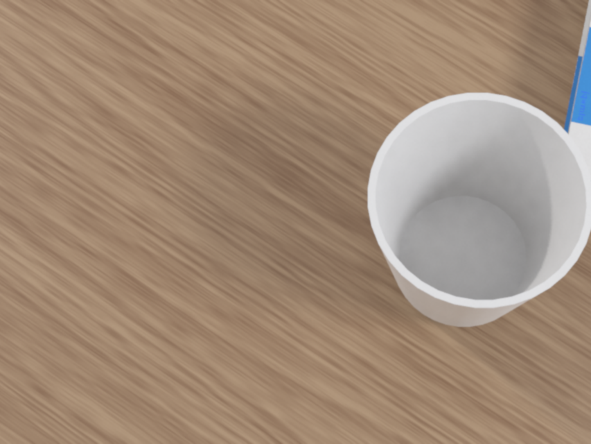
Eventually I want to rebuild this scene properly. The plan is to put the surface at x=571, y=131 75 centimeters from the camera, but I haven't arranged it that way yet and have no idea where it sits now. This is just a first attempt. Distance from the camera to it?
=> about 67 centimeters
